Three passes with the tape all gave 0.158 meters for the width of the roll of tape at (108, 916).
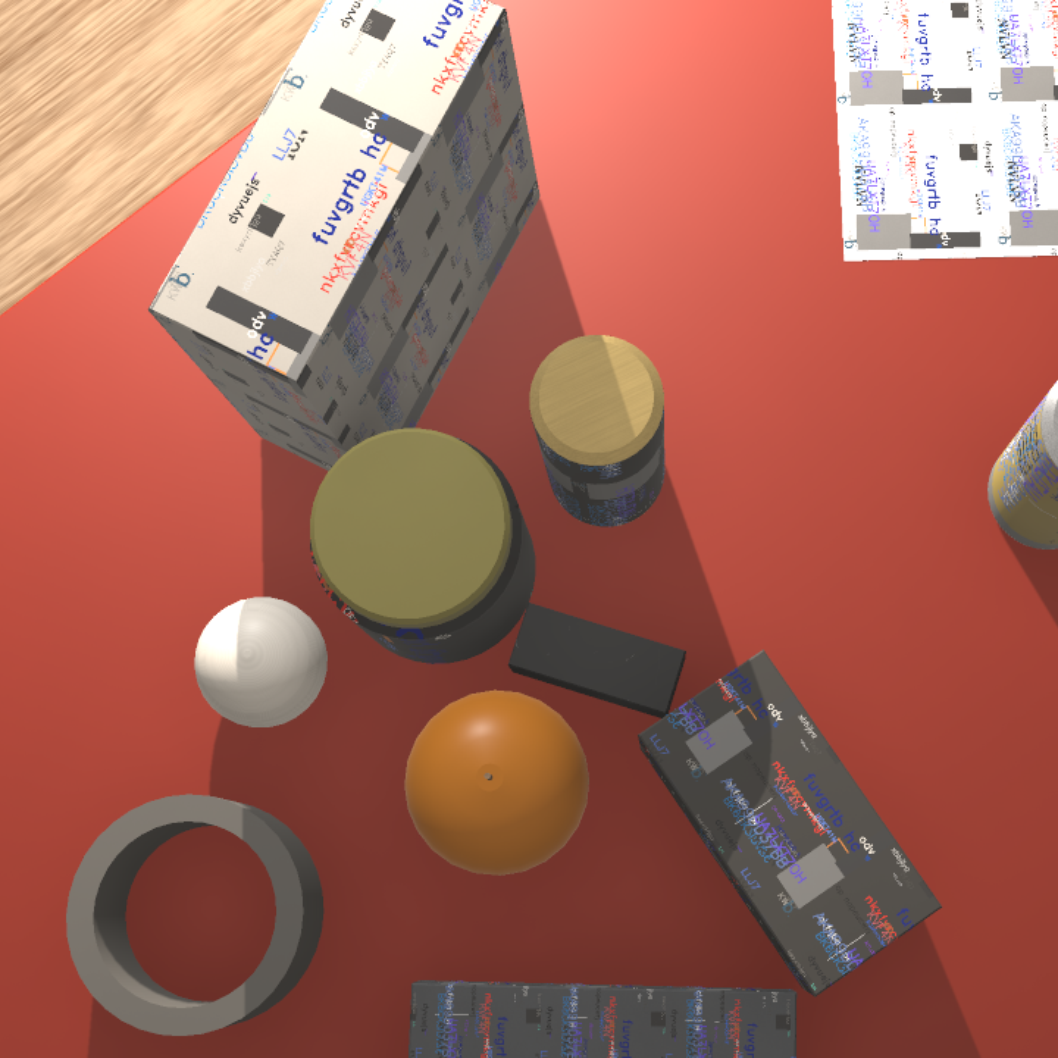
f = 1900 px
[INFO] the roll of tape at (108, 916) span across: 0.158 meters
